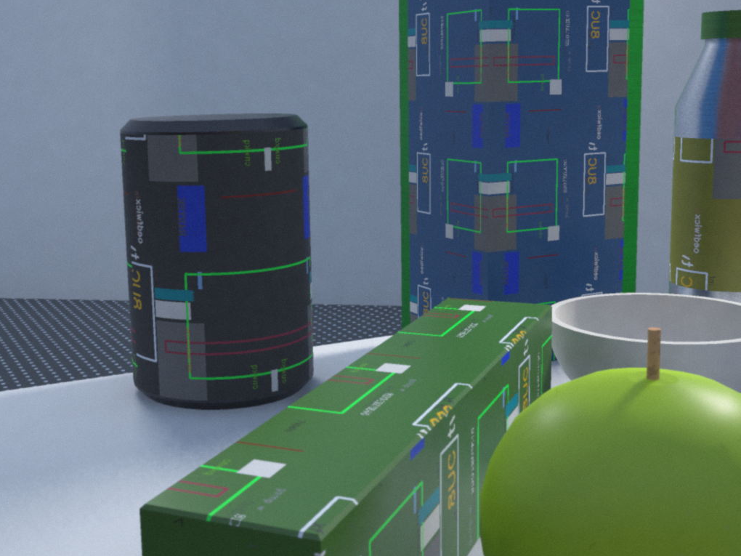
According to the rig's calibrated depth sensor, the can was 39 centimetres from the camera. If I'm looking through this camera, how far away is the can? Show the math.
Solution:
Distance: about 39.0 cm (as stated)
No estimate is needed, so the answer is 39.0 cm.
